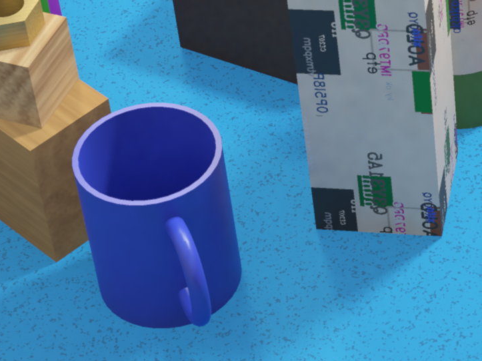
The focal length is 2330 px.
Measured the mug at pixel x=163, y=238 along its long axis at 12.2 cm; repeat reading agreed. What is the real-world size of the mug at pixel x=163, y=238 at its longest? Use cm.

12.2 cm

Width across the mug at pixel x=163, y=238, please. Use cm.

Approx. 7.8 cm

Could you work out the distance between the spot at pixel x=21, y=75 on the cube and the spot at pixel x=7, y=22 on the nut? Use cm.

Approx. 2.9 cm

